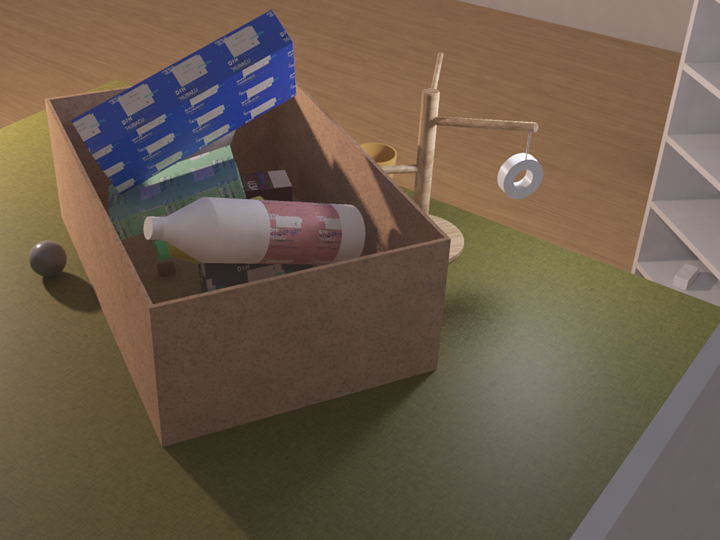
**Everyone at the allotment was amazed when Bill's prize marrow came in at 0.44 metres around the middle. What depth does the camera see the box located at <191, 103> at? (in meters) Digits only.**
1.36

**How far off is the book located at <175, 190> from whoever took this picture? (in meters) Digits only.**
1.48

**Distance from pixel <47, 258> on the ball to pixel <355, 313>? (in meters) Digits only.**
0.53

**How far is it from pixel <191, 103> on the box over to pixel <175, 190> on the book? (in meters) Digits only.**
0.17

